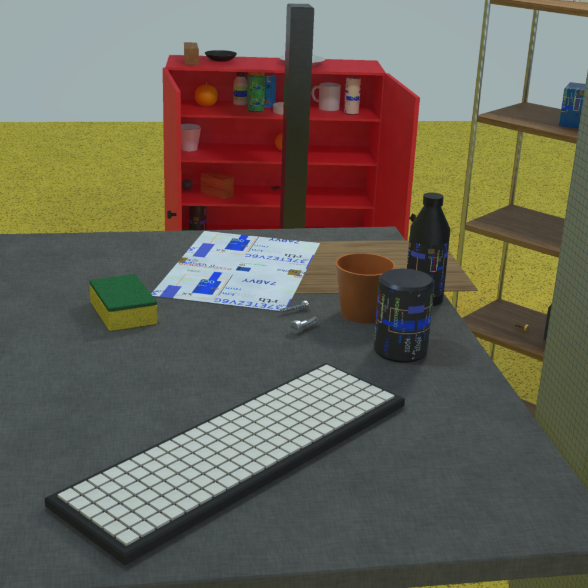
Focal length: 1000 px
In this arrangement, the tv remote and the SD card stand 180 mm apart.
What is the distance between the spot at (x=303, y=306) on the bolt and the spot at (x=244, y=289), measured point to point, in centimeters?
about 11.6 centimetres
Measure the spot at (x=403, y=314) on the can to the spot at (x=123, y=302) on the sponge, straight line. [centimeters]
about 39.5 centimetres
